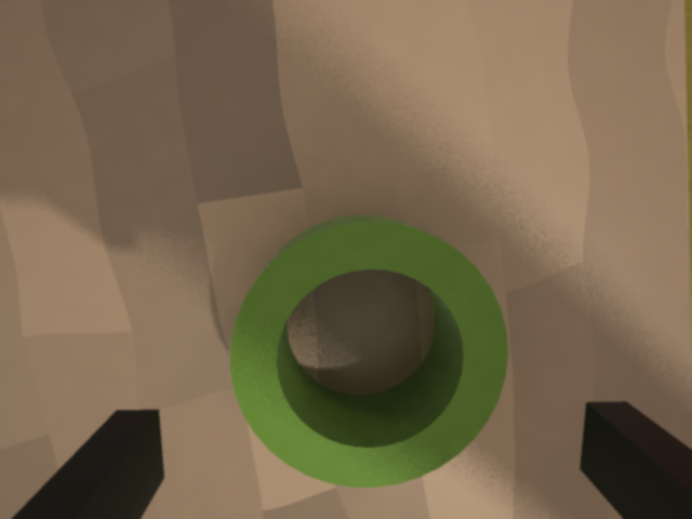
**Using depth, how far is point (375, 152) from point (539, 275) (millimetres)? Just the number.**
104

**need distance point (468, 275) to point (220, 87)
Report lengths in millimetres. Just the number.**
141

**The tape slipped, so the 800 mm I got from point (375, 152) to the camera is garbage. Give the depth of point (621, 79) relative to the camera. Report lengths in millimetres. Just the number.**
212

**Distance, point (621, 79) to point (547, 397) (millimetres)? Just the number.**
165

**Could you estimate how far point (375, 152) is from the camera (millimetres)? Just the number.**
212

